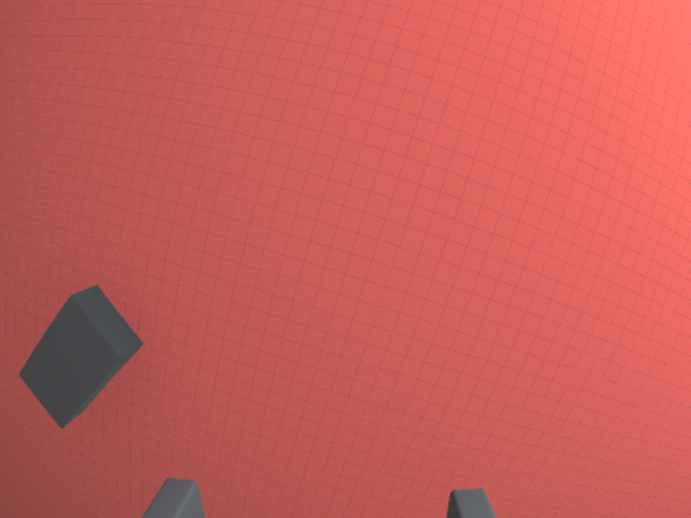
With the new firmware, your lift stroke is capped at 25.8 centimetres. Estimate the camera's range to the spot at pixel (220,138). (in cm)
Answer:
Seen from the camera, the spot at pixel (220,138) lies at a depth of 16.5 centimetres.
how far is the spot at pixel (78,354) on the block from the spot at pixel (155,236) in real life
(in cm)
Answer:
The segment joining the spot at pixel (78,354) on the block and the spot at pixel (155,236) has a length of 6.4 centimetres.
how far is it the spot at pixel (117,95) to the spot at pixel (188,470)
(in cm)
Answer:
The distance from the spot at pixel (117,95) to the spot at pixel (188,470) is 18.5 centimetres.
